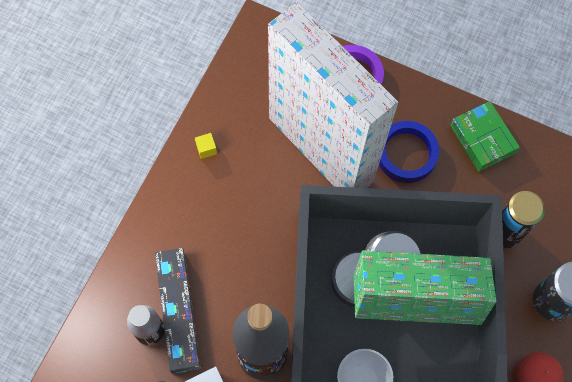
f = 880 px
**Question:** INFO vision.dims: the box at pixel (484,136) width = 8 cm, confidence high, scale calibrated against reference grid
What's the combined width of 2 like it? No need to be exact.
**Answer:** 16 cm

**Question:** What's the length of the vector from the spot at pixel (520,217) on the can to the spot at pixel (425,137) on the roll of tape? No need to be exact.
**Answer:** About 24 cm

